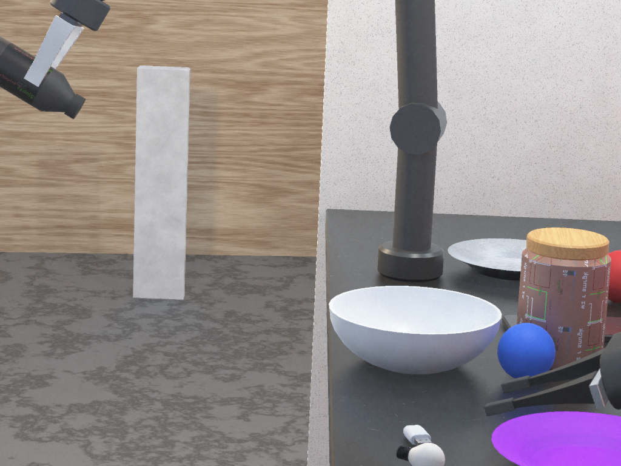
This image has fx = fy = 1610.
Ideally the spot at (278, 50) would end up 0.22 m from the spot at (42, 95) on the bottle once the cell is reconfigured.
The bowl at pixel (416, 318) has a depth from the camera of 1.69 m.
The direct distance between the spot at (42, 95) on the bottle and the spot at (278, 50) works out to 2.67 m.
